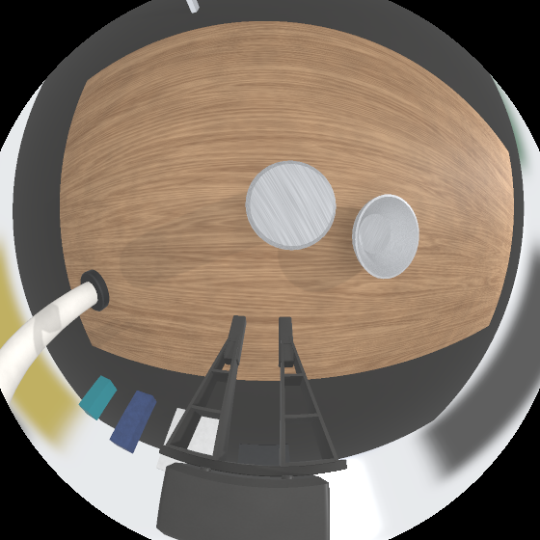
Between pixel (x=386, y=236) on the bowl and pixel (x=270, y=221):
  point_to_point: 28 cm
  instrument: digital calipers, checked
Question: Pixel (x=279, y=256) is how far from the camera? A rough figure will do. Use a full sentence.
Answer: The distance from the camera to pixel (x=279, y=256) is 34 cm.

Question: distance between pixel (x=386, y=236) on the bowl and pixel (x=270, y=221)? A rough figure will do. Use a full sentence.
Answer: The distance from pixel (x=386, y=236) on the bowl to pixel (x=270, y=221) is 28 cm.

